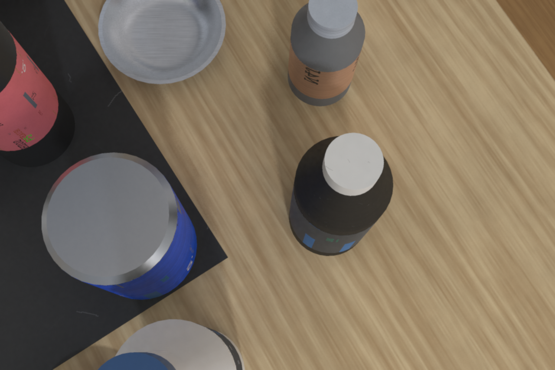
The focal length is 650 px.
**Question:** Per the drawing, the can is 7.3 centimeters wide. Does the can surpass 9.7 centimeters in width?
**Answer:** No.

